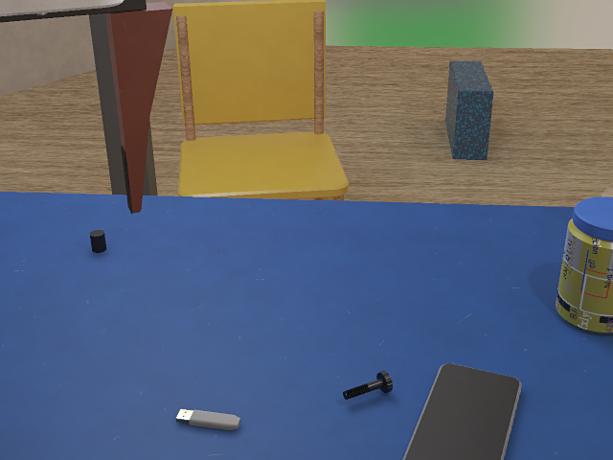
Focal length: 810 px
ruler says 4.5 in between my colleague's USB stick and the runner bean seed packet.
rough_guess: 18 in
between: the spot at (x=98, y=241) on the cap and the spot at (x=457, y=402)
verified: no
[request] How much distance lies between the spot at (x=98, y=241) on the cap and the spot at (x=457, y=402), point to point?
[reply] About 18.7 in.
